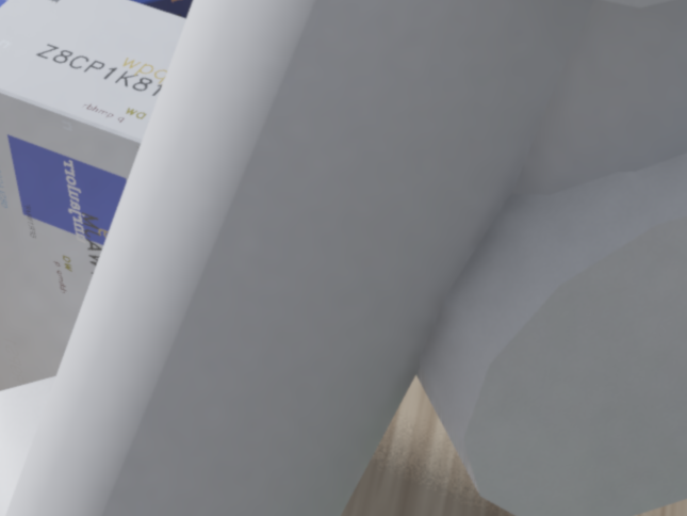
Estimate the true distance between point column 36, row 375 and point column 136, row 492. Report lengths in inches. 9
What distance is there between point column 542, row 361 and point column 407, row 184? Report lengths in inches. 2
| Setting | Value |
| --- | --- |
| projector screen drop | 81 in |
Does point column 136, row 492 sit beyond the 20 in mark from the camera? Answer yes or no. No
